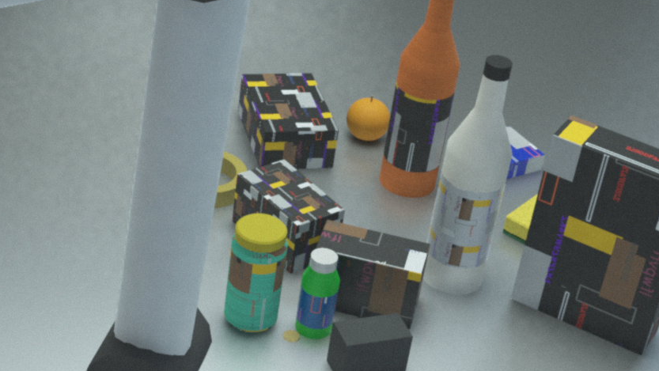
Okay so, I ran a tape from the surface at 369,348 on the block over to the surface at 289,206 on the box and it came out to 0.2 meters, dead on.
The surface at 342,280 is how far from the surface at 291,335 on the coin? Straight line: 0.07 meters.
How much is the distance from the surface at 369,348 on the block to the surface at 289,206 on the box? That's given as 0.2 meters.
